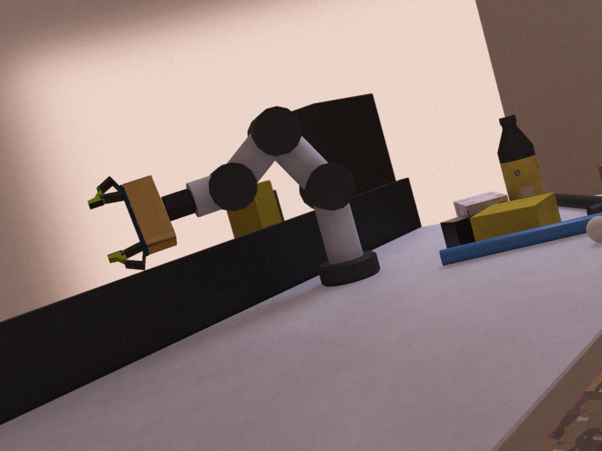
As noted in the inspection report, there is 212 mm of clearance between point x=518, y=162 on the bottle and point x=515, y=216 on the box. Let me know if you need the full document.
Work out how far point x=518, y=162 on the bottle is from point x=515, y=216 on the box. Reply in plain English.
A straight line from point x=518, y=162 on the bottle to point x=515, y=216 on the box would be 212 mm long.
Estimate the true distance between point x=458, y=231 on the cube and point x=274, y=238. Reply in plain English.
Taking depth into account, point x=458, y=231 on the cube and point x=274, y=238 are 403 mm apart.
